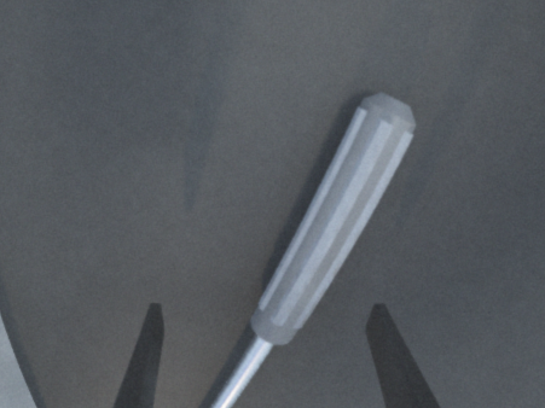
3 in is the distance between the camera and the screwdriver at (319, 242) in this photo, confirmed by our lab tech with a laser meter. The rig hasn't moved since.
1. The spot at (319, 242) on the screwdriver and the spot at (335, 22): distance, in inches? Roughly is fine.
2 in
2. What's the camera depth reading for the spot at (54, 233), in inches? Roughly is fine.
3 in from the camera.
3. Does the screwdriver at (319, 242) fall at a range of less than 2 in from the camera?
nope
